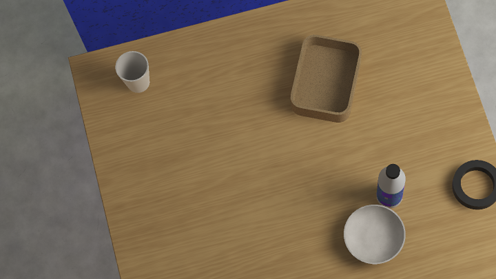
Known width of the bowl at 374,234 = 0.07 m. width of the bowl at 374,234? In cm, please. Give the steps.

True size: about 7.0 cm (as stated)
No estimate is needed, so the answer is 7.0 cm.
